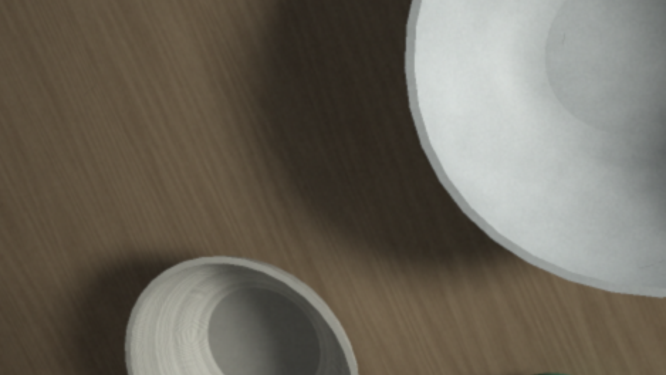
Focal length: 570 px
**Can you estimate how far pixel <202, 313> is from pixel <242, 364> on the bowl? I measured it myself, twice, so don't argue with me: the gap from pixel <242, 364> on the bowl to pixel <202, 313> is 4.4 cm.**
As the crow flies, pixel <242, 364> on the bowl to pixel <202, 313> is 4.4 cm.

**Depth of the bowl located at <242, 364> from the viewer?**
The distance from the camera to the bowl located at <242, 364> is 37.5 cm.

